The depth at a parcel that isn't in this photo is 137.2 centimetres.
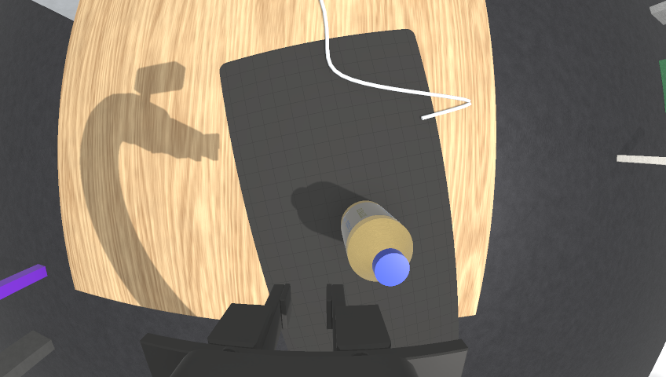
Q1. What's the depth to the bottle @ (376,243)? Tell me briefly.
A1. The bottle @ (376,243) sits about 25.2 centimetres away.

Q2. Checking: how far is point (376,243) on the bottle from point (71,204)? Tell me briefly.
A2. Around 53 centimetres.

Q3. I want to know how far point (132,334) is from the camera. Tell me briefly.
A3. About 121.9 centimetres from the camera.

